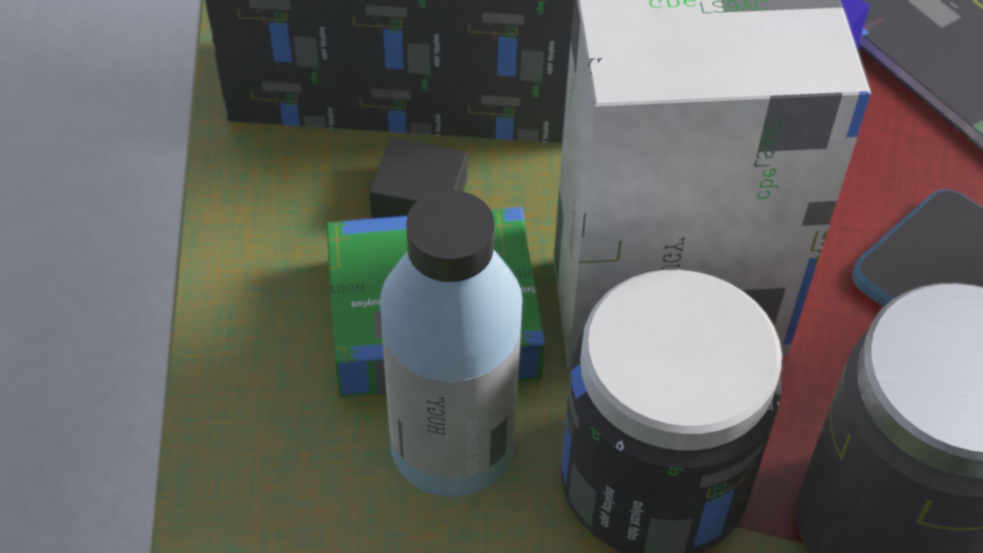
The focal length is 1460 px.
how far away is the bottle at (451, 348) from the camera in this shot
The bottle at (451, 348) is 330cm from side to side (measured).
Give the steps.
330cm can't be right, so I'll go by the picture.
Physical span ≈ 5.0 cm
Edge pixels: (382, 340), (519, 346)
Apparent span = √((519 - 382)² + (346 - 340)²) = 137 px
Depth = focal length × physical span / apparent span = 1460 × 5.0 / 137 = 53.3 cm
